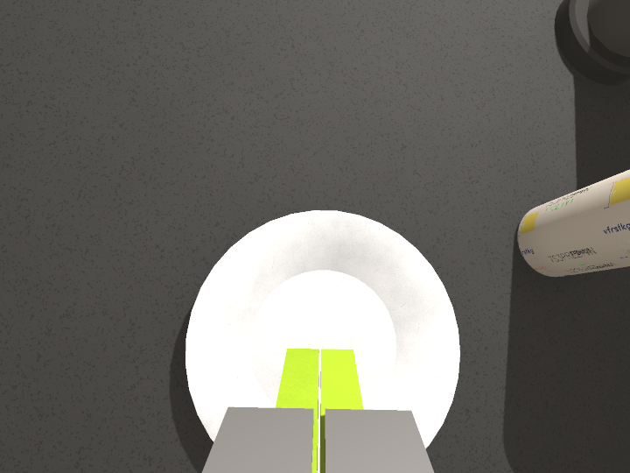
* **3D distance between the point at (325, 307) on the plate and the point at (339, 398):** 0.175 meters
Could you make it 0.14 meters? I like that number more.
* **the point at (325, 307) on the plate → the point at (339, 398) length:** 0.175 meters
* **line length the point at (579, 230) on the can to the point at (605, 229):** 0.018 meters
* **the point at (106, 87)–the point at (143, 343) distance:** 0.171 meters
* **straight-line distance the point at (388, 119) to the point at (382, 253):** 0.103 meters
